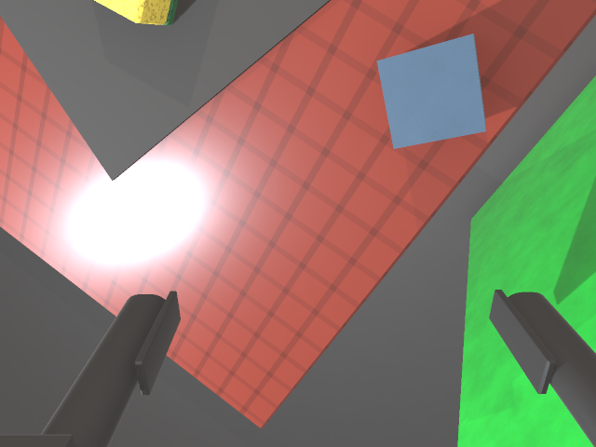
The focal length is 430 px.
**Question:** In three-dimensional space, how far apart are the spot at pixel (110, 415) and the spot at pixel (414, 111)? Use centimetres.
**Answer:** roughly 17.6 cm

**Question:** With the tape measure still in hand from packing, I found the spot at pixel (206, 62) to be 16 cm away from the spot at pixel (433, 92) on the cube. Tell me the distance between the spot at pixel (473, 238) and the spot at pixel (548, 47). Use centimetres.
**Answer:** roughly 90.6 cm

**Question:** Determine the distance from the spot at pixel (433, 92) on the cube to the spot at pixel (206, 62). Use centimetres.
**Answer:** 16 cm

